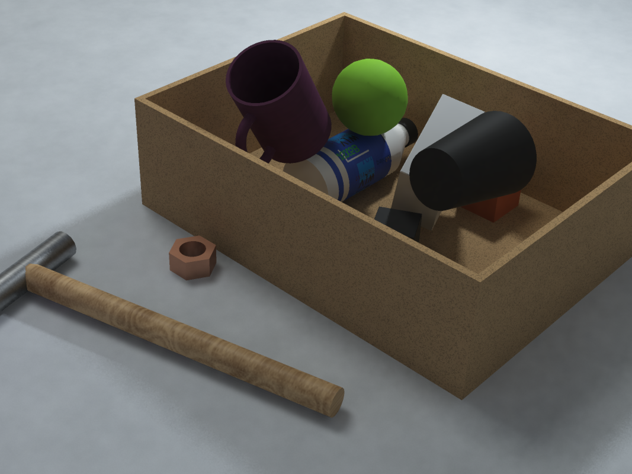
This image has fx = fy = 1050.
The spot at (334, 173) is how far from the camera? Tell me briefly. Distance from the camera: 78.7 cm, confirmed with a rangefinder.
78.7 cm from the camera.

